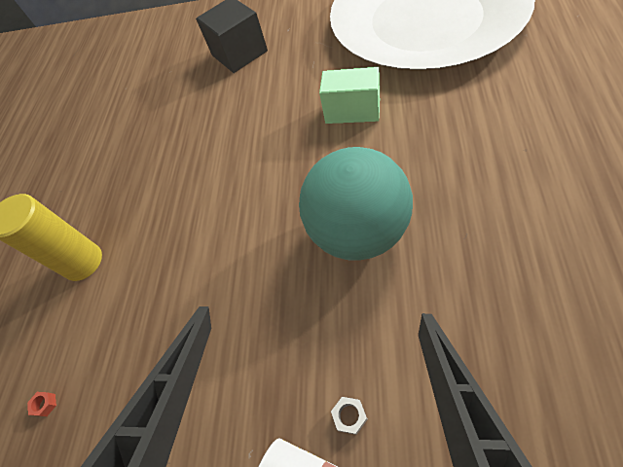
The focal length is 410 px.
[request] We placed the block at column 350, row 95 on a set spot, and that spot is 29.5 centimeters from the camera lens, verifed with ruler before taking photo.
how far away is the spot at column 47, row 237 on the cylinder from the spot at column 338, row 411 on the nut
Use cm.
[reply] 20.2 centimeters.
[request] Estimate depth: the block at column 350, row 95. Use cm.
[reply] 29.5 centimeters.
